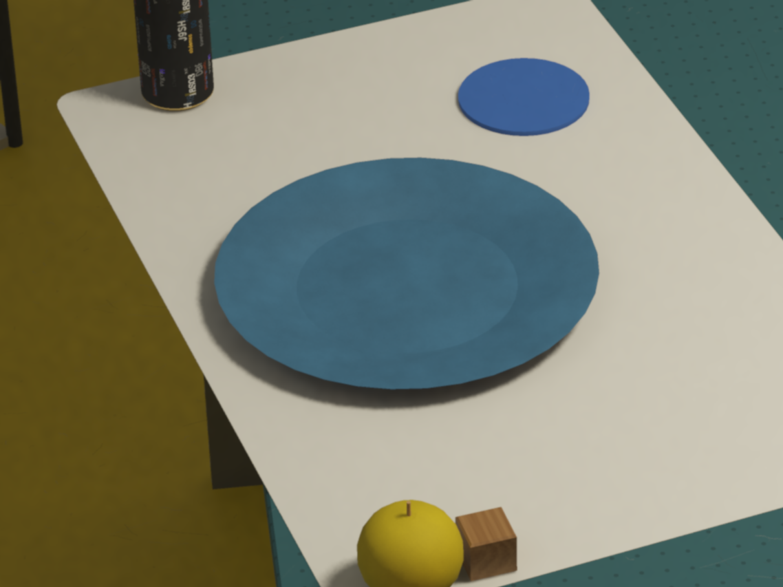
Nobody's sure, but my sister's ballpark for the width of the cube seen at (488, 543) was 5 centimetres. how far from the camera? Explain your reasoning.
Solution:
True size ≈ 3.3 cm
Endpoints: (463, 548), (516, 537)
Apparent size = √((516 - 463)² + (548 - 537)²) = 54 px
Focal length ≈ 3500 px
Depth = focal length × true size / apparent size = 3500 × 3.3 / 54 = 213.9 cm
